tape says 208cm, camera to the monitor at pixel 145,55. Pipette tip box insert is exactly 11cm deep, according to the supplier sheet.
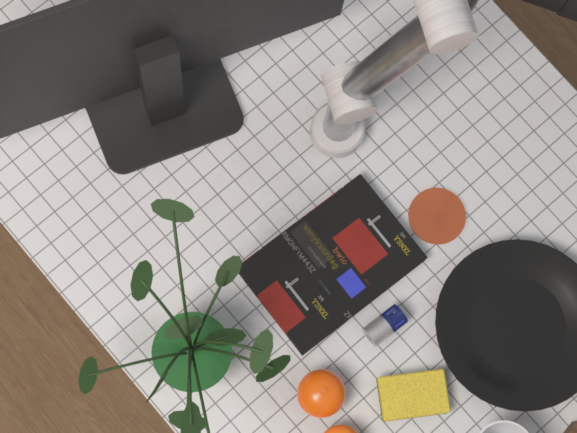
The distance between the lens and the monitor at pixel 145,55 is 208cm.
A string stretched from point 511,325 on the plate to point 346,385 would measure 35cm.
